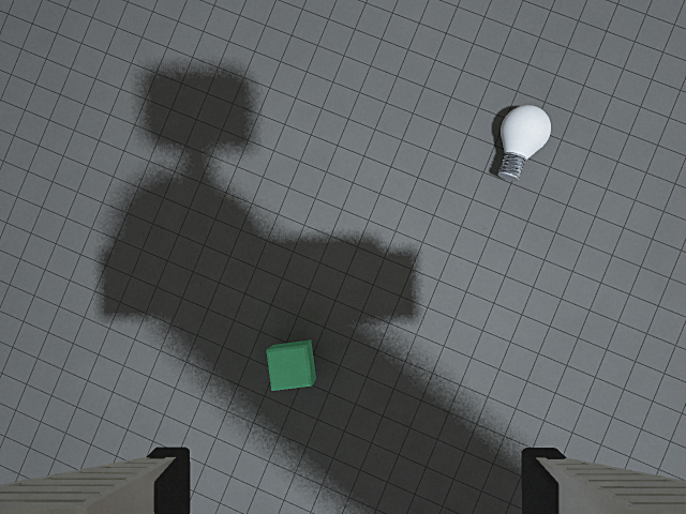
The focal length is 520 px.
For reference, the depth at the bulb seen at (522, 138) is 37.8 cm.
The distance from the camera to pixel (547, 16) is 41.1 cm.
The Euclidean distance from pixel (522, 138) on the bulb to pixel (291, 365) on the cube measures 23.6 cm.
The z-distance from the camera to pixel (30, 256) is 43 cm.
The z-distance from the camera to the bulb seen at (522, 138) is 37.8 cm.
